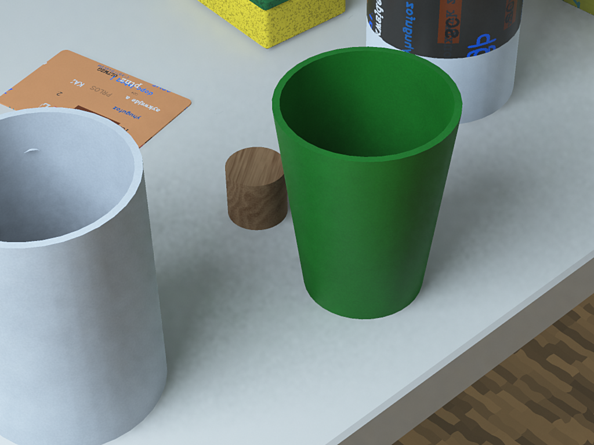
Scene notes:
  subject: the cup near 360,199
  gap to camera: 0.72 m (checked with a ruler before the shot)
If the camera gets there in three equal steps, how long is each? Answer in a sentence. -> That would be 0.24 m.
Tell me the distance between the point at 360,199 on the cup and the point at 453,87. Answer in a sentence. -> It comes to 0.083 m.
